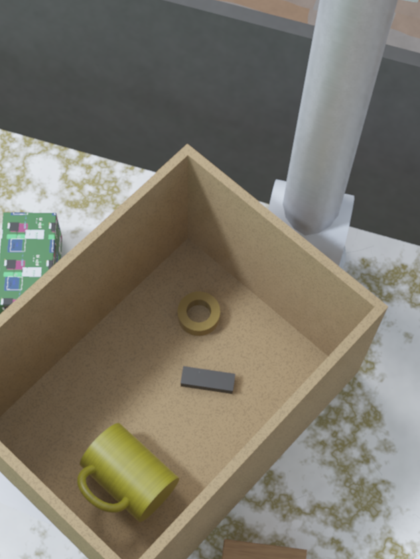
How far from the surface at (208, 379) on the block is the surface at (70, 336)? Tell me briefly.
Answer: ~18.1 centimetres
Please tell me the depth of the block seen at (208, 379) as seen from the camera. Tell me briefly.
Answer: The block seen at (208, 379) sits about 130.1 centimetres away.
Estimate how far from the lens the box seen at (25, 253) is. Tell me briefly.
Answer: Roughly 130.7 centimetres.
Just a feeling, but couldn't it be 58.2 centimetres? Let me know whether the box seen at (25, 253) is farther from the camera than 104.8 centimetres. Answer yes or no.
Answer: yes
